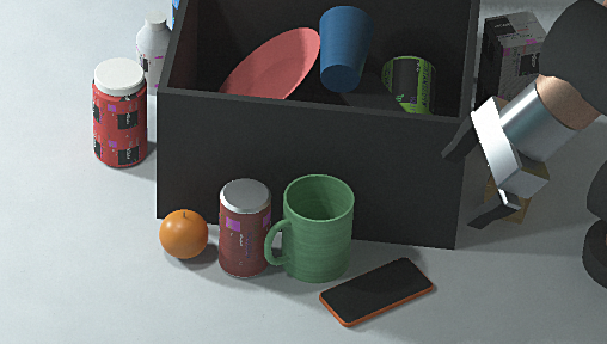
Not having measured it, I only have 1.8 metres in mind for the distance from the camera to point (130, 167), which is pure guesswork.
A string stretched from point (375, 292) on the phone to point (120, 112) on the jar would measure 0.42 metres.
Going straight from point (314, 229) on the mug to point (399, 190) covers 0.14 metres.
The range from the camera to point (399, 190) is 2.95 metres.
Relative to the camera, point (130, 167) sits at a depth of 3.1 metres.
